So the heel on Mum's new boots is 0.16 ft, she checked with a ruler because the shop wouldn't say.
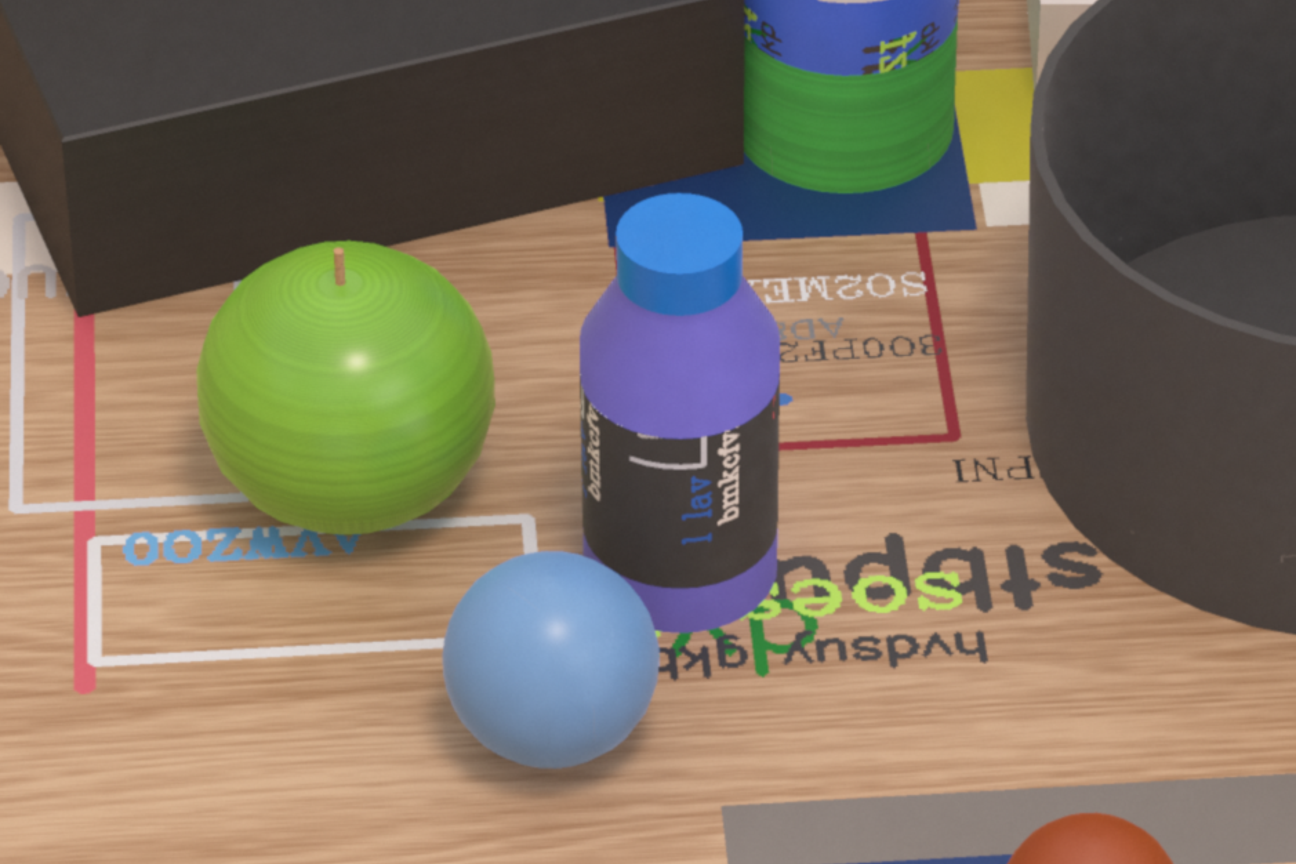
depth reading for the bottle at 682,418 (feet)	4.6
